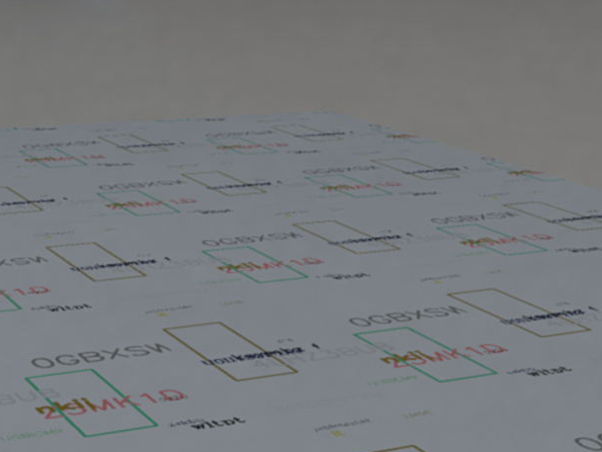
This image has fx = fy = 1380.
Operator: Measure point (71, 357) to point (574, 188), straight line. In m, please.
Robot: 0.179 m
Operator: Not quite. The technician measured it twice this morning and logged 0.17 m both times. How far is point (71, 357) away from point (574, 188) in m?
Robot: 0.17 m
